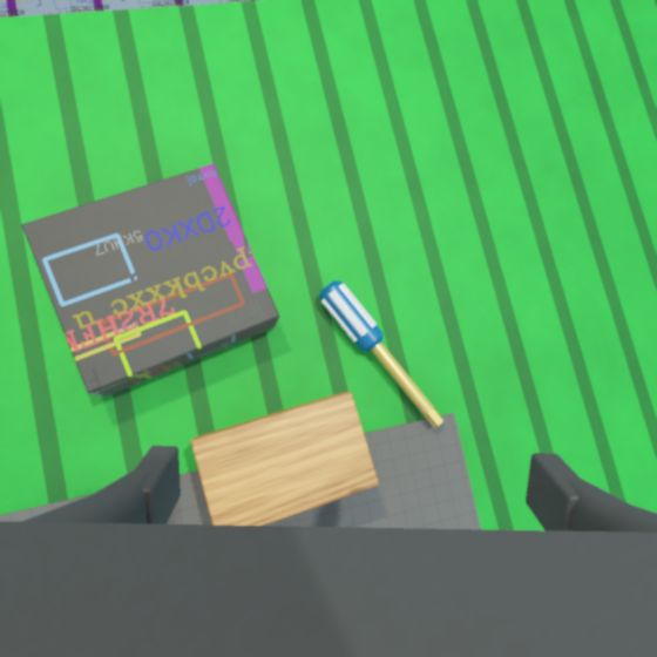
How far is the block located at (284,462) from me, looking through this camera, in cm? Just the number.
26
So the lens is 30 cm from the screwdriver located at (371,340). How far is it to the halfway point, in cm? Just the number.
15
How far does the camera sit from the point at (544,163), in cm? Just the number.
36
